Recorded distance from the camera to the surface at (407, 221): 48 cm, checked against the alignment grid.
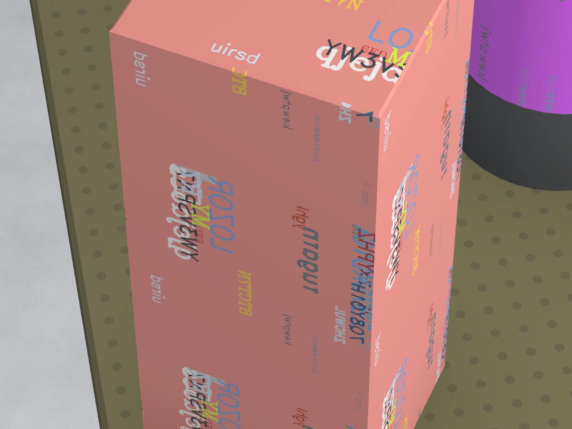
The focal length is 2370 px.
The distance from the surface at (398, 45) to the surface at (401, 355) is 10 cm.
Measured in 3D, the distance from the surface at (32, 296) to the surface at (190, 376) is 74 cm.
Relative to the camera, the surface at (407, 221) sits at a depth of 48 cm.
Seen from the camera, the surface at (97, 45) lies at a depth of 64 cm.
